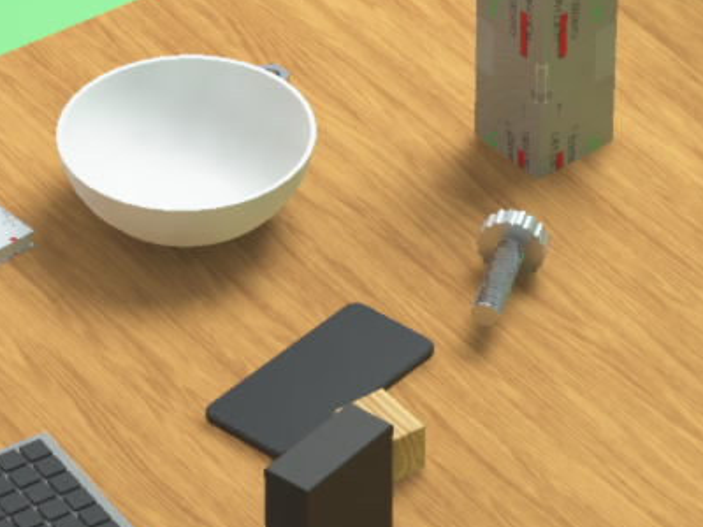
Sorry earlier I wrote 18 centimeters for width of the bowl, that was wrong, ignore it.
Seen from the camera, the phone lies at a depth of 334 centimeters.
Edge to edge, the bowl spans 17 centimeters.
